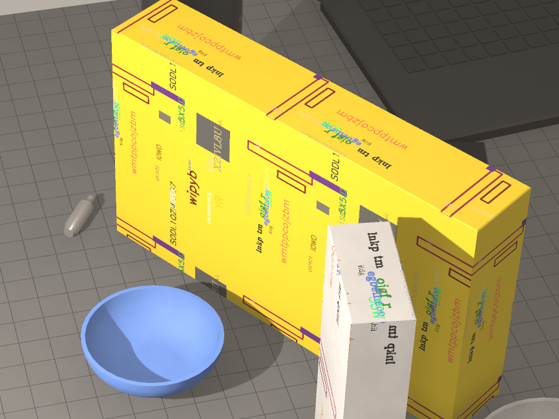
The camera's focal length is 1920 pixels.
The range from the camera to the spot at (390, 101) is 158 cm.
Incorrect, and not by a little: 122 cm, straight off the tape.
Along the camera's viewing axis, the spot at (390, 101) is 122 cm out.
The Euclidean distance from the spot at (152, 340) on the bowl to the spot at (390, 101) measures 26 cm.
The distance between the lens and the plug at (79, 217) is 113 cm.
